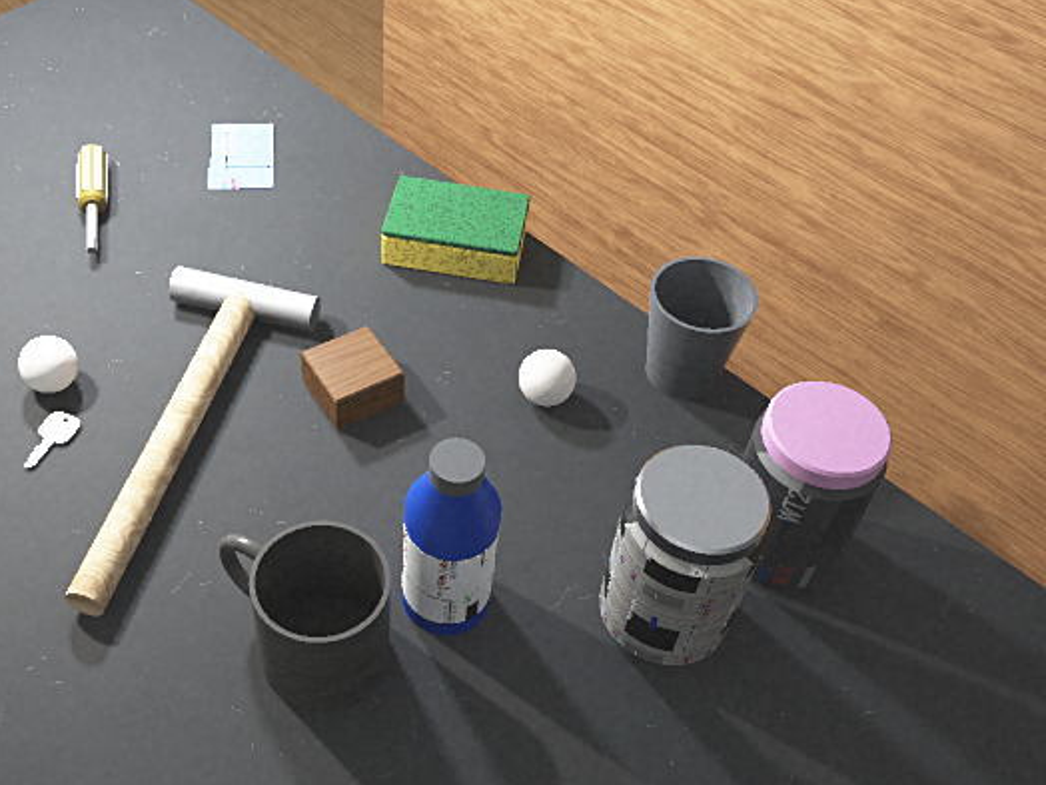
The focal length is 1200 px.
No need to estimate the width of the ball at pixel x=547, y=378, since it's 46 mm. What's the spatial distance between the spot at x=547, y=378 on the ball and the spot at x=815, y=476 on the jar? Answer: Around 250 mm
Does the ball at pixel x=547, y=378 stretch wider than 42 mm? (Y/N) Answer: Y
